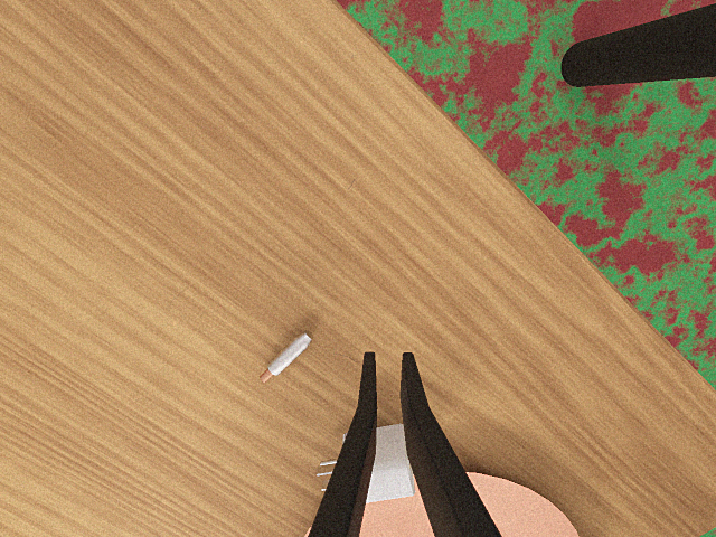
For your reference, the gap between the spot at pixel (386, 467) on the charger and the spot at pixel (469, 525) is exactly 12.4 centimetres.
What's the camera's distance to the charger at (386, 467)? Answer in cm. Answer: about 18.5 centimetres
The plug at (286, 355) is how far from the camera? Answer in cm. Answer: about 18.7 centimetres
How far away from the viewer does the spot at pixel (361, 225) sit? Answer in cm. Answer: about 17.3 centimetres
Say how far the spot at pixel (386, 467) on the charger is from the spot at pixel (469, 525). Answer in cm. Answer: 12.4 centimetres
